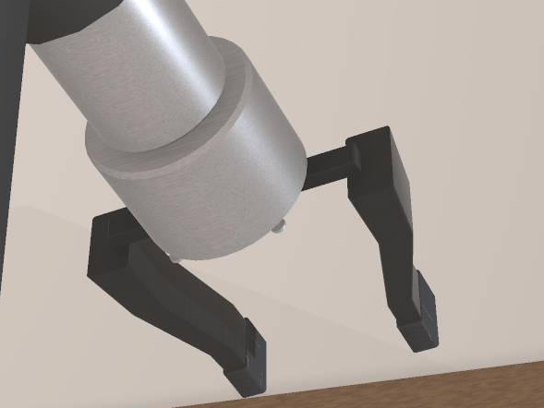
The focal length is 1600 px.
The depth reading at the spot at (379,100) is 440.9 centimeters.
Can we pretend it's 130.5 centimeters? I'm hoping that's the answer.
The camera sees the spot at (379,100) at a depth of 440.9 centimeters.
